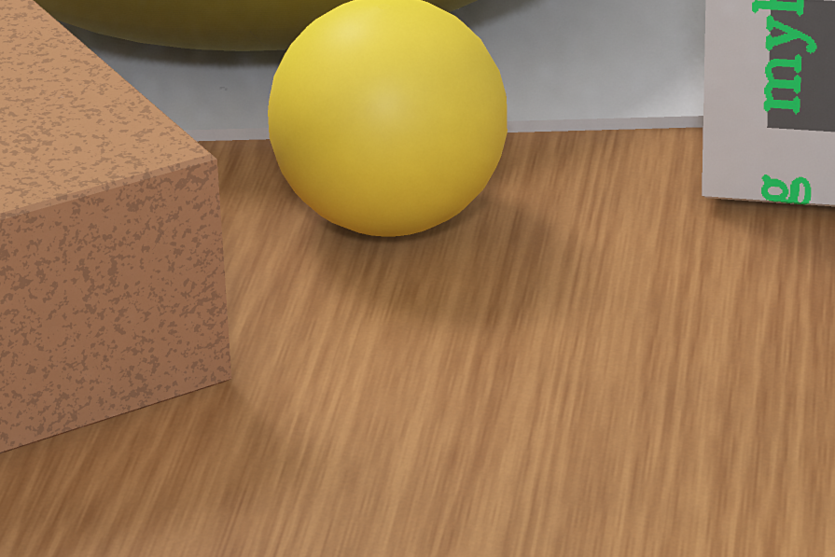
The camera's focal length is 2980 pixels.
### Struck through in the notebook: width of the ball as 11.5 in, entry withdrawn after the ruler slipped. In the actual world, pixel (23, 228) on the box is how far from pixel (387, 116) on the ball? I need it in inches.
3.1

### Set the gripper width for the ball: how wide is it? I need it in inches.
1.7

